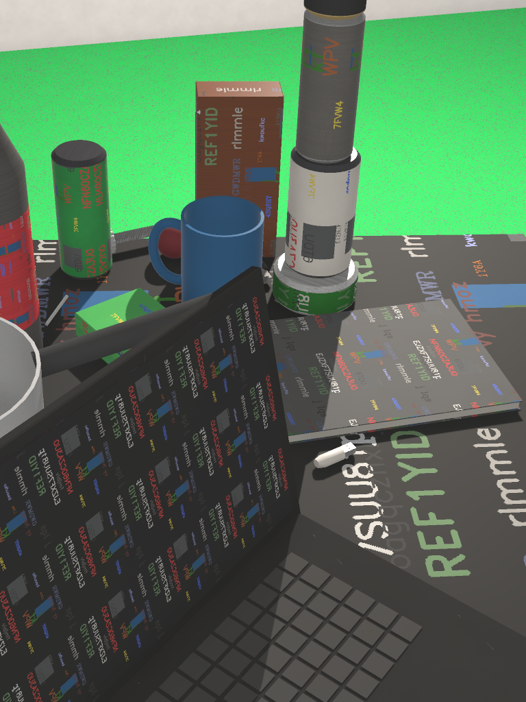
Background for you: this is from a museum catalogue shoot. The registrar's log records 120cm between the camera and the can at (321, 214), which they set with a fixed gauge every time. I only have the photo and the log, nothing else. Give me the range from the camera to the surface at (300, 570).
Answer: That's 92.8cm.
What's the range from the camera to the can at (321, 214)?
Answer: That's 120cm.
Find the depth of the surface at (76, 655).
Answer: Depth: 77.8cm.
